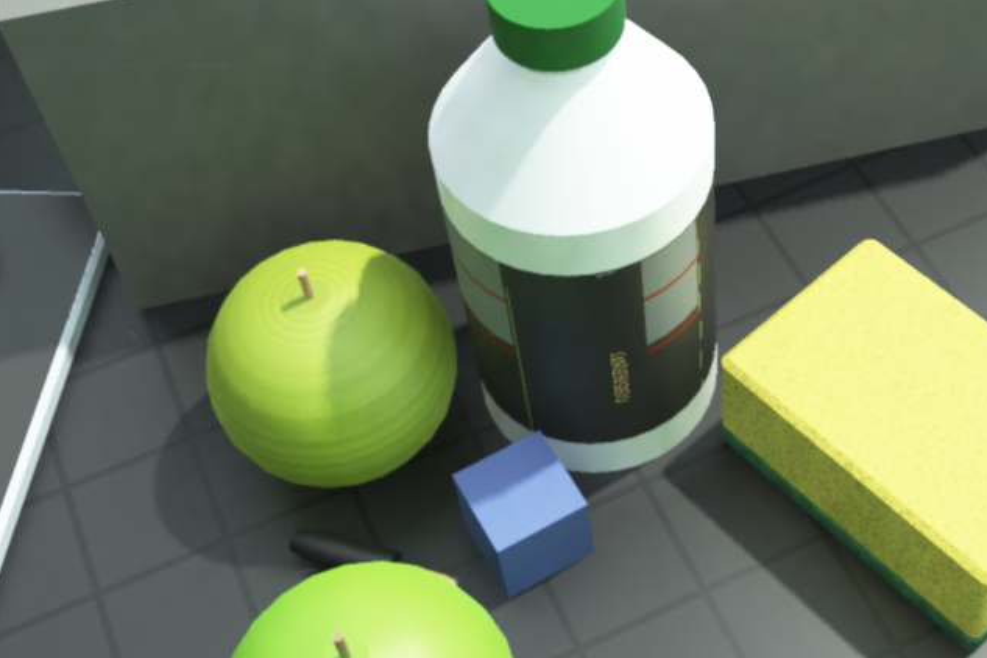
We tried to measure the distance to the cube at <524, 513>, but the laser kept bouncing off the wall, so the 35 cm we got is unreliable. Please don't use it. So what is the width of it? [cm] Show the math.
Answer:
Depth ≈ 41.2 cm
Endpoints: (475, 539), (574, 485)
Apparent span = √((574 - 475)² + (539 - 485)²) = 113 px
Focal length ≈ 1630 px
Actual span = depth · apparent span / focal length = 41.2 · 113 / 1630 = 2.9 cm
